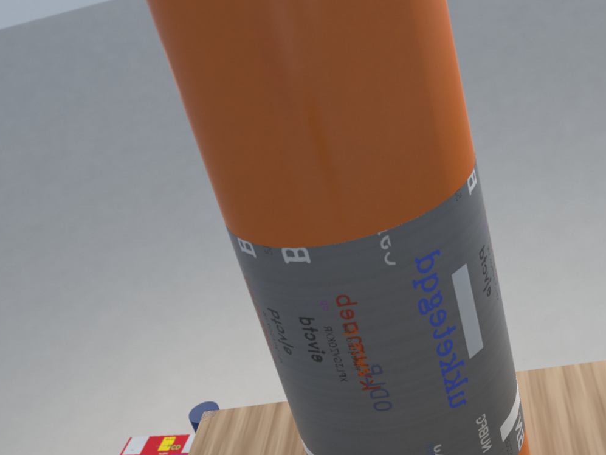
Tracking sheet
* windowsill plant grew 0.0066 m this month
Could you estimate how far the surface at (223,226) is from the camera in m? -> 1.46 m
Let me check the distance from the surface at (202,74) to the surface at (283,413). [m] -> 0.242 m
